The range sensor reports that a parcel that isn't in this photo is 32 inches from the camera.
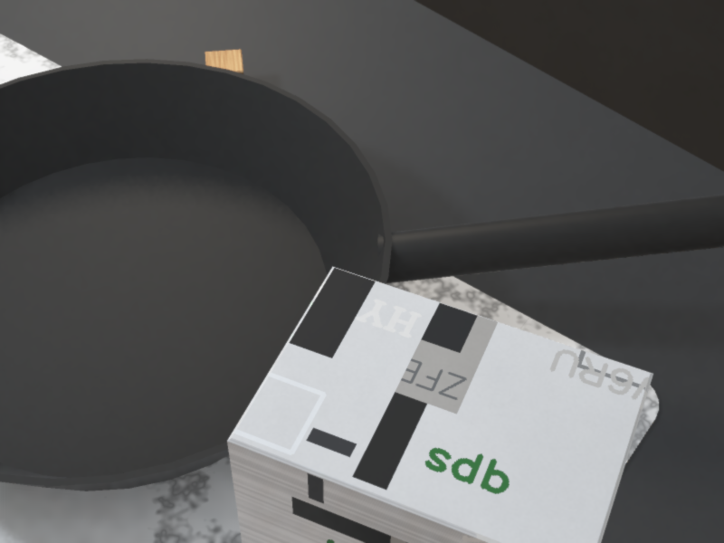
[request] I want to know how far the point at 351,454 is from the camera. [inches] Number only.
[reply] 10
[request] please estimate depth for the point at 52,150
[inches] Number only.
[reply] 21.1
